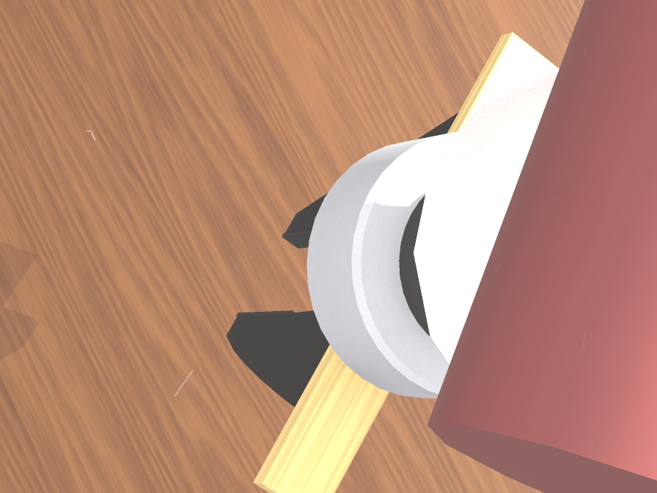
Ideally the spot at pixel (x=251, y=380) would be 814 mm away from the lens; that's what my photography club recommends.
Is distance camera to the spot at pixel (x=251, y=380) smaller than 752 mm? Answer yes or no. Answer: Yes
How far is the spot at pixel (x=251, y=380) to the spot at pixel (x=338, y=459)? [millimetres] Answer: 182 mm
